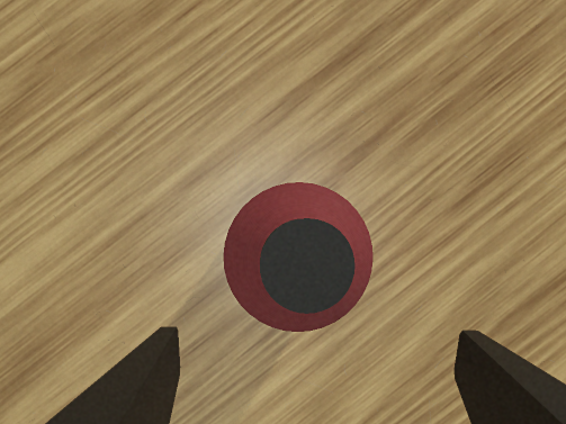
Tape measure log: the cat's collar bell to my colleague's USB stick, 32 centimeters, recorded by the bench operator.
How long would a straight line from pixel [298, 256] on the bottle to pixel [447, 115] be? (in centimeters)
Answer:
16.7 cm
